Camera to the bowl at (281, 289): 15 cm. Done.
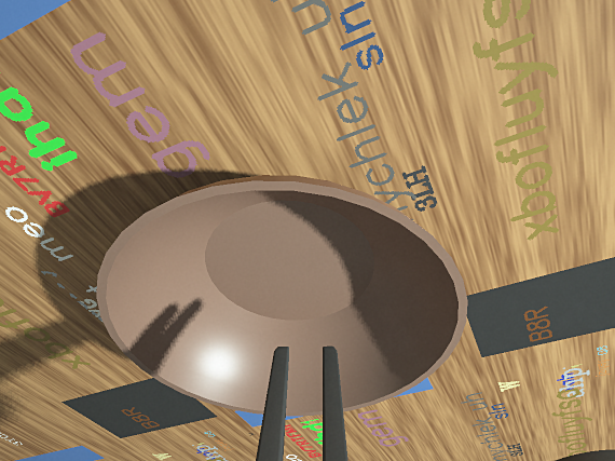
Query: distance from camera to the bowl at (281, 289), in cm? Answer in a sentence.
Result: The camera is 15 cm from the bowl at (281, 289).
